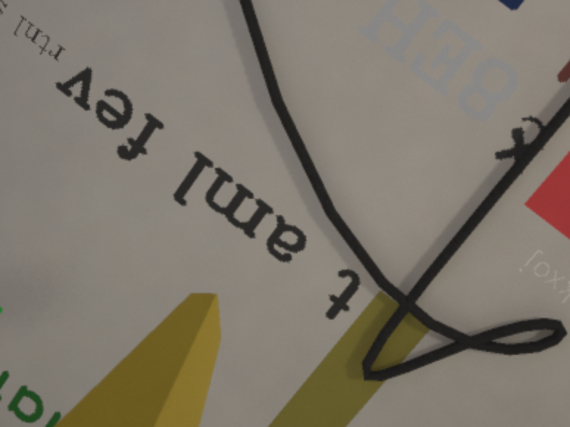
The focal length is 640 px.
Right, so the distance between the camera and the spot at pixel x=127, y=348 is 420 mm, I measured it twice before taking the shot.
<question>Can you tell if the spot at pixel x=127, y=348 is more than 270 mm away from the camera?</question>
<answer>Yes.</answer>
